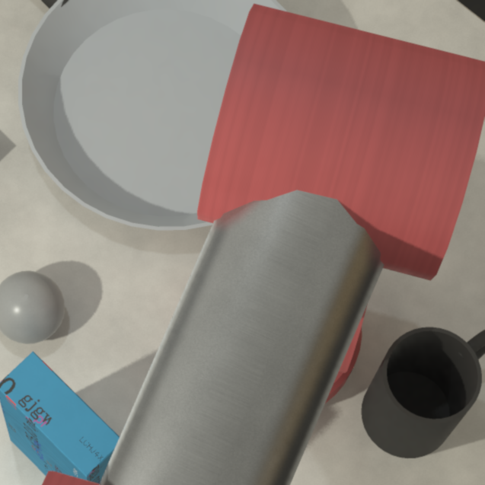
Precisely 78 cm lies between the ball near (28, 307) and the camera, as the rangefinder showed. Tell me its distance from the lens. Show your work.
Distance = 78.0 cm (as stated)
There's nothing to calculate: the depth is 78.0 cm.
